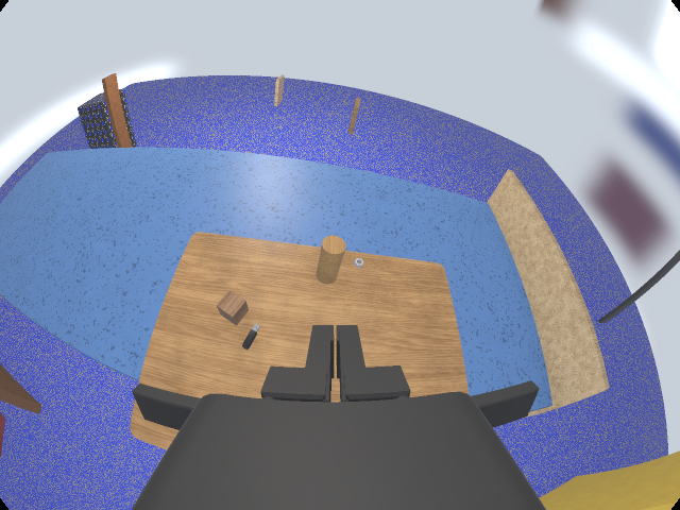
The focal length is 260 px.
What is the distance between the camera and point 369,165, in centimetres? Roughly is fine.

216

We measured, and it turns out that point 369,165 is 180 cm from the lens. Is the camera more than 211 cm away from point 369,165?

No

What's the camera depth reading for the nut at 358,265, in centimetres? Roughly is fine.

41

